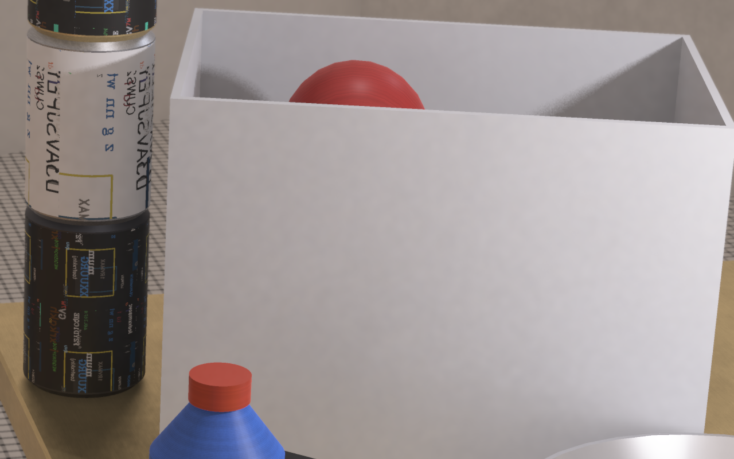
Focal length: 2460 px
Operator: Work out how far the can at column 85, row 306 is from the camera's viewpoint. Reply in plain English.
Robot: The camera sees the can at column 85, row 306 at a depth of 1.45 m.
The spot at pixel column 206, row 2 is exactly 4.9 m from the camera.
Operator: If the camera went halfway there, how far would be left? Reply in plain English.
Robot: That would be 2.45 m.
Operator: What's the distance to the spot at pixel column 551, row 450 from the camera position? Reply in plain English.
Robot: The spot at pixel column 551, row 450 has a depth from the camera of 1.36 m.
